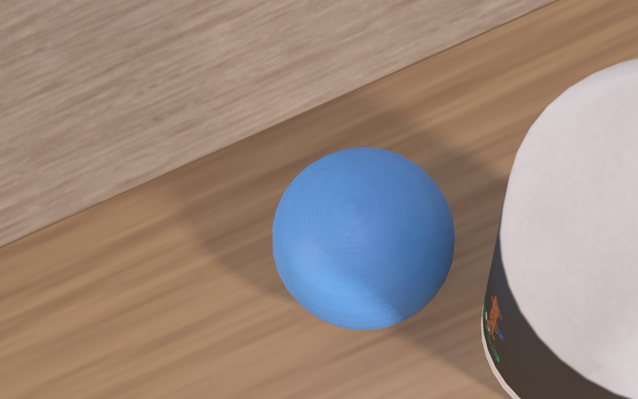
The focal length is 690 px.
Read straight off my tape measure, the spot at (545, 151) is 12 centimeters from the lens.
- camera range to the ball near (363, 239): 20 centimeters
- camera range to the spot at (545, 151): 12 centimeters
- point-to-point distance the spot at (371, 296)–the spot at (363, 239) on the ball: 2 centimeters
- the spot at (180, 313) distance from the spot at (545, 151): 17 centimeters
